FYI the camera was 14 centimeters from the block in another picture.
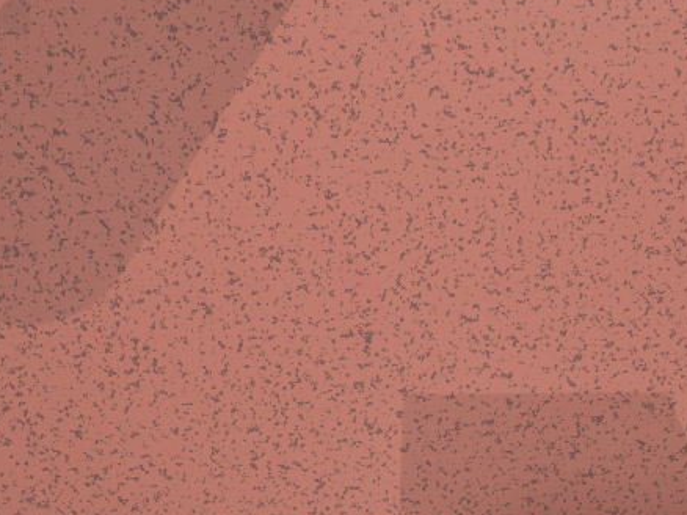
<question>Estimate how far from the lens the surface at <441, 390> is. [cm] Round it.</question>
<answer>24</answer>
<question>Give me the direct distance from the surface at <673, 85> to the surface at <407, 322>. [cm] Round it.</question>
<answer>14</answer>
